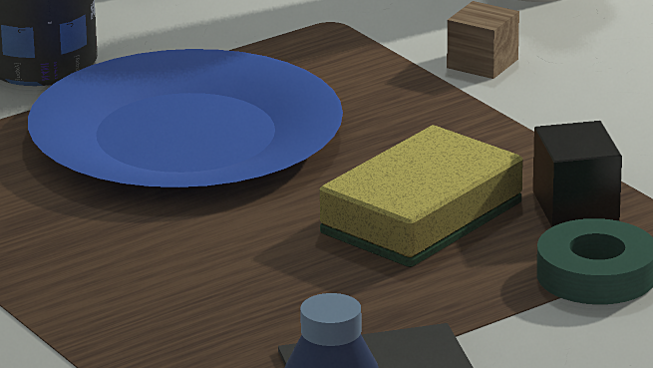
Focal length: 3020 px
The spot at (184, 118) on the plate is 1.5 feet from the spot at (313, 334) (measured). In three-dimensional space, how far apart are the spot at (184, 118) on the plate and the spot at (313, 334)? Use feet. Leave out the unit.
1.5
